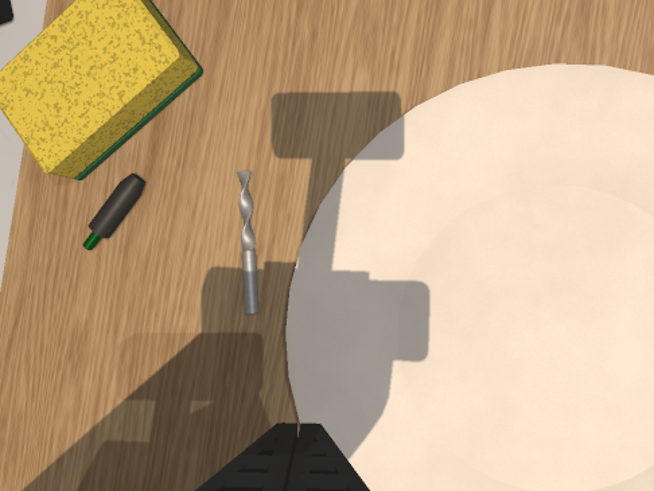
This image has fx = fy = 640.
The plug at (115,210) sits 32.9 cm from the camera.
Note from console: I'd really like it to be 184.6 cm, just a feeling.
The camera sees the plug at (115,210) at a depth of 32.9 cm.
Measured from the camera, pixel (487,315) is 29.1 cm away.
